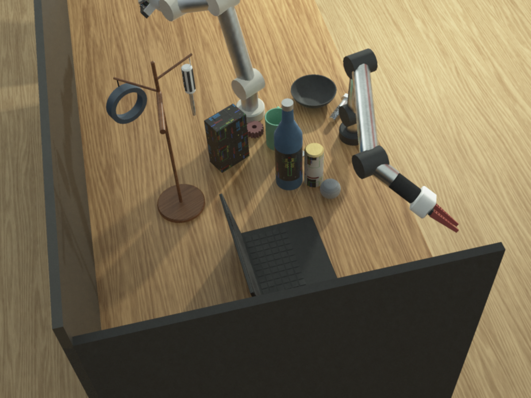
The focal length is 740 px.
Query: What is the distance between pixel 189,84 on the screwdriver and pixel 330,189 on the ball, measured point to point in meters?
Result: Approx. 0.5 metres.
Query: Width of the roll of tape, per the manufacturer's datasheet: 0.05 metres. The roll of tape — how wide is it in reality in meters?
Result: 0.05 metres.
